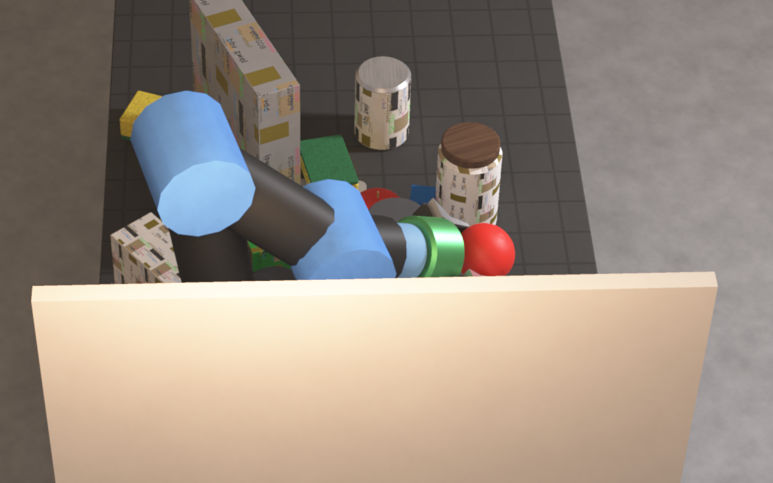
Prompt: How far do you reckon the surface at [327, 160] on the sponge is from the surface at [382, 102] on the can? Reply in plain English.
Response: Measured point to point, the surface at [327, 160] on the sponge and the surface at [382, 102] on the can are 0.11 metres apart.

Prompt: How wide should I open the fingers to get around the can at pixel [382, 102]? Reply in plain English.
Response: In reality, the can at pixel [382, 102] is 0.07 metres wide.

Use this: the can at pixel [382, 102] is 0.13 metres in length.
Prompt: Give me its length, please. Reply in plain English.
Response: The longest visible dimension of the can at pixel [382, 102] is 0.13 metres.

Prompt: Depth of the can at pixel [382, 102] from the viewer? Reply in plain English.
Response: The camera depth at the can at pixel [382, 102] is 2.97 metres.

